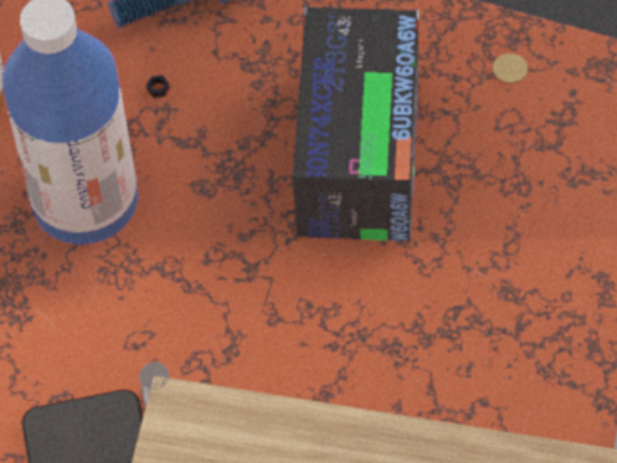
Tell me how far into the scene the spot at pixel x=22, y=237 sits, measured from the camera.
5.3ft

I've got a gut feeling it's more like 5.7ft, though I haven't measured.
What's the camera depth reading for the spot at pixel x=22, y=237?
5.3ft

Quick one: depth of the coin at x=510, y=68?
5.5ft

